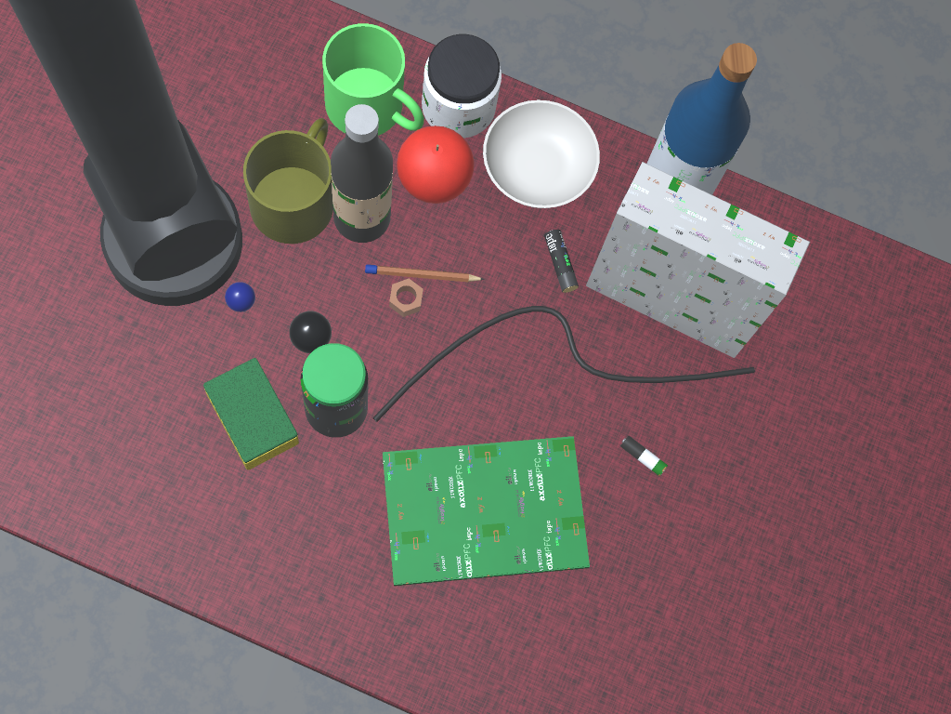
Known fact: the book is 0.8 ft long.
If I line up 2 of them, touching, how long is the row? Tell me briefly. It works out to 1.6 ft.
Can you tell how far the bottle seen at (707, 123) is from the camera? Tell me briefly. That's 5.8 ft.
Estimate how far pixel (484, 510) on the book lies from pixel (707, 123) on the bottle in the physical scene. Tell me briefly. I get 1.8 ft.
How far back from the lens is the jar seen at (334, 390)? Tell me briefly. 5.8 ft.
